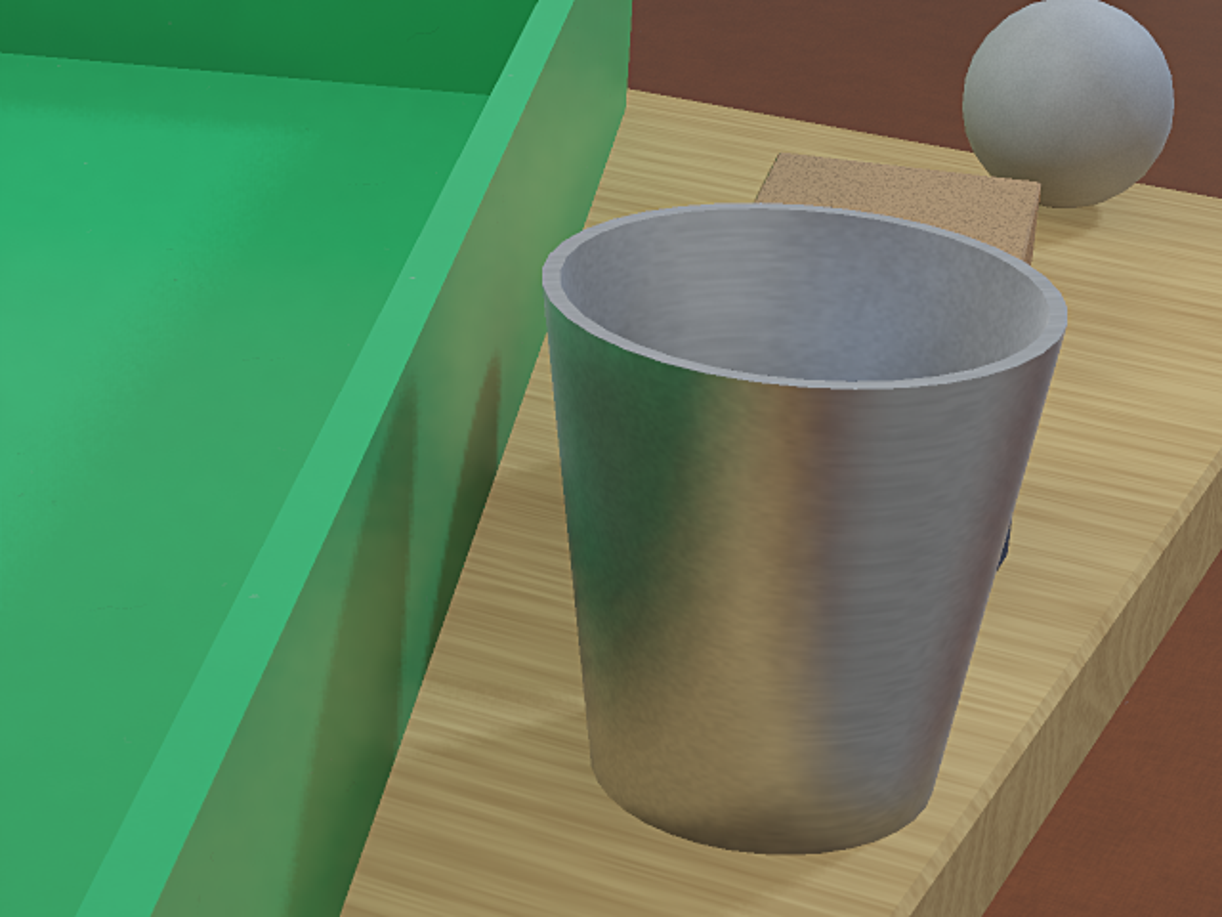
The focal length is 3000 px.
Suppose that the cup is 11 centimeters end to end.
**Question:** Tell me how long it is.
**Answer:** It's 11 centimeters long.

